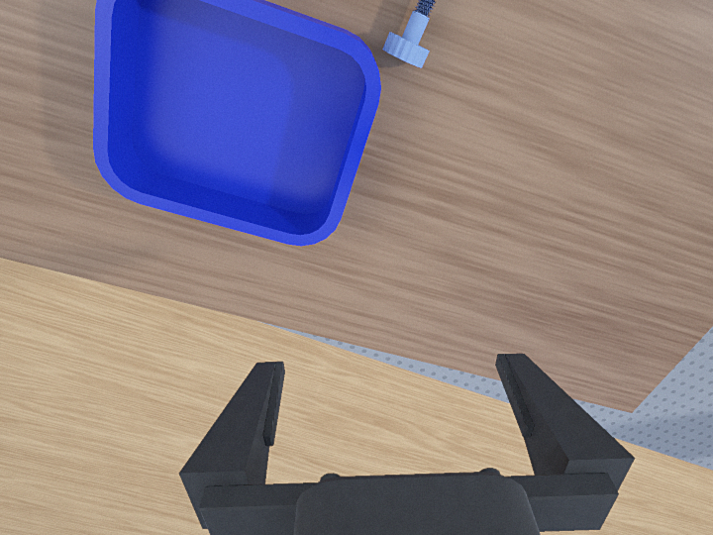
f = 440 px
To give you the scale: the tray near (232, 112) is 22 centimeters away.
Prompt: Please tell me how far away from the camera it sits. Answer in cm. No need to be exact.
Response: 22 centimeters

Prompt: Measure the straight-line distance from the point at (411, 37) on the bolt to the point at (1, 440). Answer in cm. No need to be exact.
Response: ~193 centimeters

